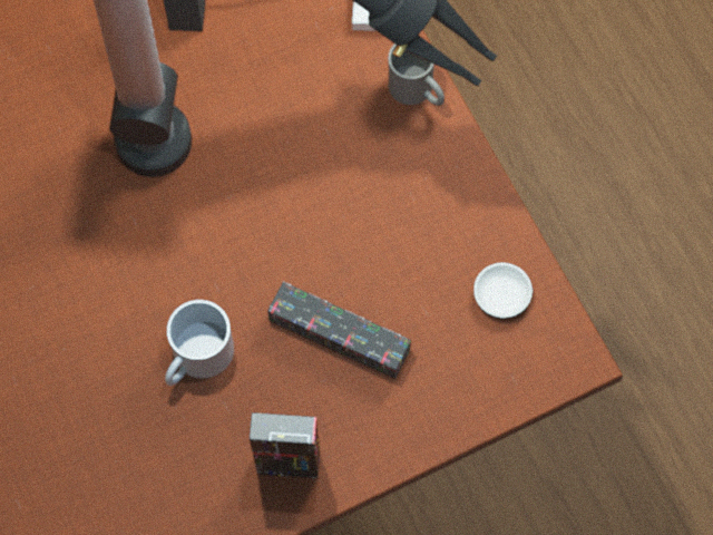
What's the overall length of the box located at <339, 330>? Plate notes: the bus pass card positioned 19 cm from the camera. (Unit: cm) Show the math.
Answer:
Distance ≈ 265.4 cm
Edge pixels: (274, 299), (404, 360)
Size in the image = √((404 - 274)² + (360 - 299)²) = 144 px
Focal length ≈ 1910 px
True size = distance × size in the image / focal length = 265.4 × 144 / 1910 = 20.0 cm
